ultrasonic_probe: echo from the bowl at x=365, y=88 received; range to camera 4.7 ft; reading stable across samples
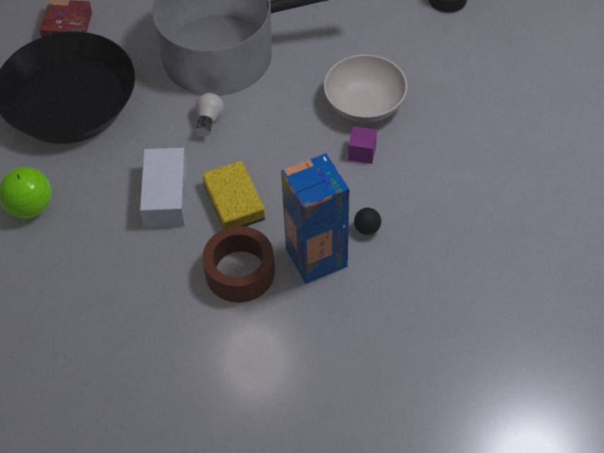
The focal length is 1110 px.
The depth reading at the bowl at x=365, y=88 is 4.7 ft.
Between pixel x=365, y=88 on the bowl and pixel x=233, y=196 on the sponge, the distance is 0.8 ft.
